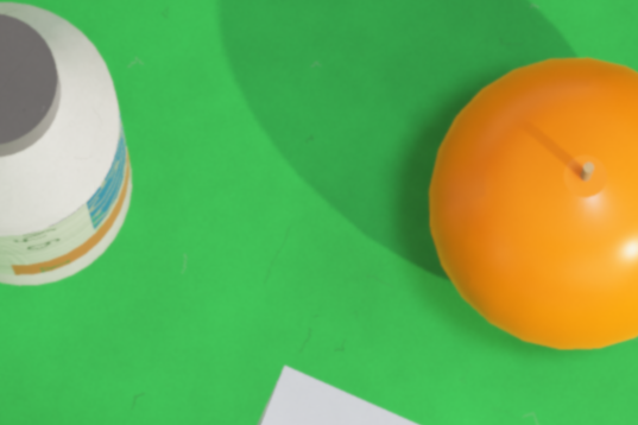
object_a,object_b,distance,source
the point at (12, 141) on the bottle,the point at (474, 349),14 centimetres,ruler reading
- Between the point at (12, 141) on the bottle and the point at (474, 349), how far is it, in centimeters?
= 14
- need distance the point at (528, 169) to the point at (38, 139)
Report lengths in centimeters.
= 10.4
